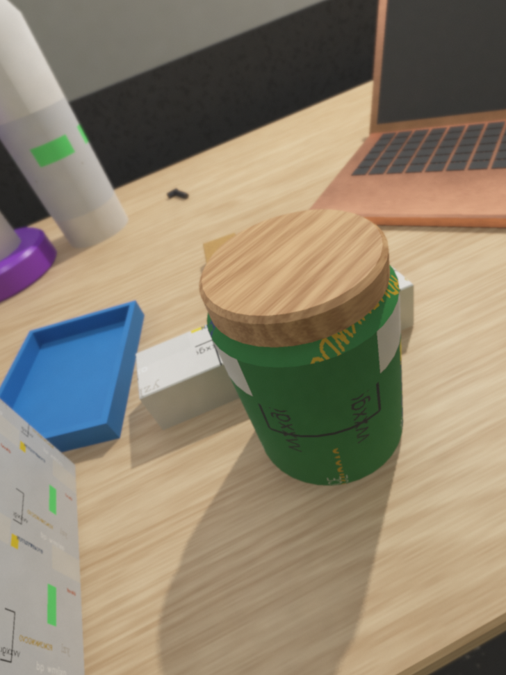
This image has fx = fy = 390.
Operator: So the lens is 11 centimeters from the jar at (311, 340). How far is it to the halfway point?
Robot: Going by the figure you gave, it's 5.5 centimeters.
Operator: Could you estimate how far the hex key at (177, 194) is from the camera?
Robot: It's 46 centimeters away.
